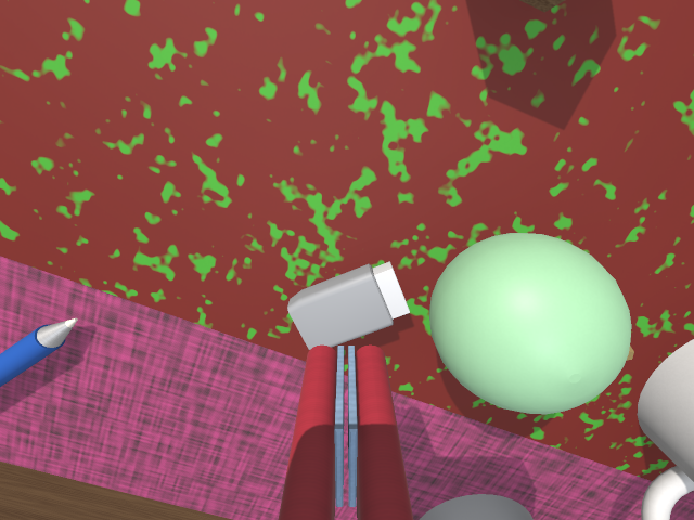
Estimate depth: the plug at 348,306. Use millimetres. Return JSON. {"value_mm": 131}
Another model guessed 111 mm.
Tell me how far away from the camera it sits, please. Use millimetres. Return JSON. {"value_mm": 131}
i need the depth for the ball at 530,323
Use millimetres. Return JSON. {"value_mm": 87}
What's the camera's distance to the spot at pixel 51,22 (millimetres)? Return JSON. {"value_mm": 107}
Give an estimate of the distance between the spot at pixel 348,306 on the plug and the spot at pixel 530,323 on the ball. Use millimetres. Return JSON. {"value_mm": 65}
